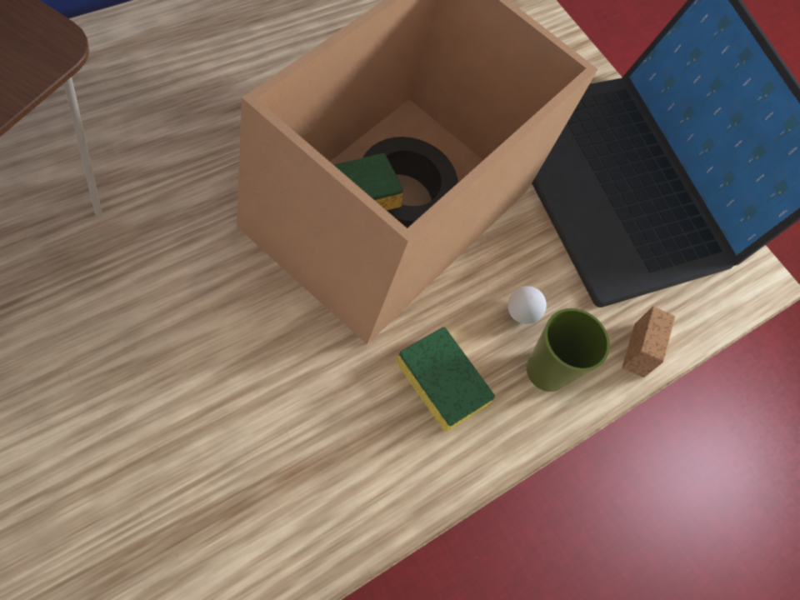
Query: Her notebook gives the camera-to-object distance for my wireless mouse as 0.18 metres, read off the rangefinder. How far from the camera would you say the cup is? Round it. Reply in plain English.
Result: The cup is at a depth of 0.91 metres.
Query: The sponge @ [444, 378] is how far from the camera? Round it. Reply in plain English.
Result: The camera is separated from the sponge @ [444, 378] by 0.87 metres.
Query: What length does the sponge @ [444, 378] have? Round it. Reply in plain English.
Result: The longest visible dimension of the sponge @ [444, 378] is 0.1 metres.
